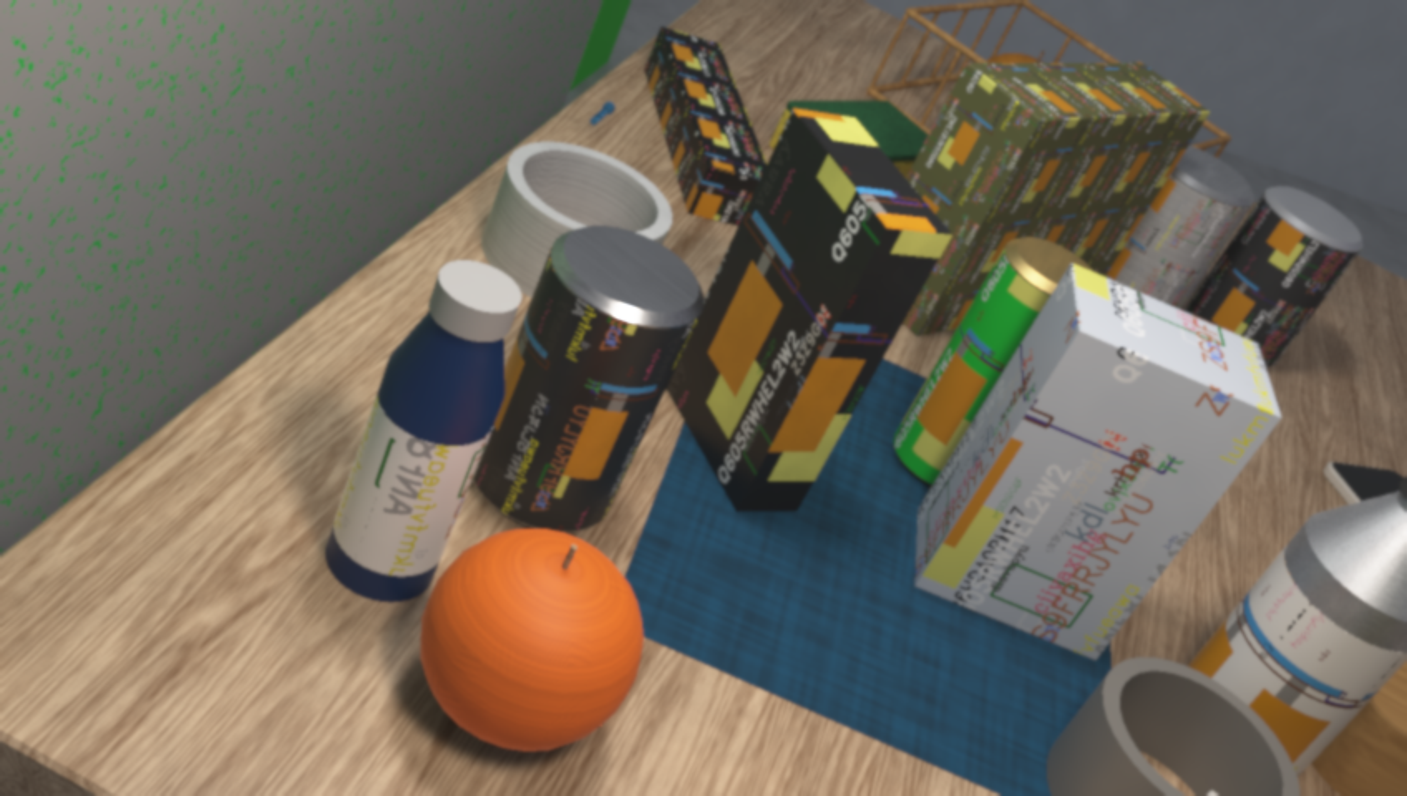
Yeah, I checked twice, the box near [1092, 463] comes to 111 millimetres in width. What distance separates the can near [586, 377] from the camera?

The camera is 610 millimetres from the can near [586, 377].

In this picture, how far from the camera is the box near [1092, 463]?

680 millimetres from the camera.

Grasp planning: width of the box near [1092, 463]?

111 millimetres

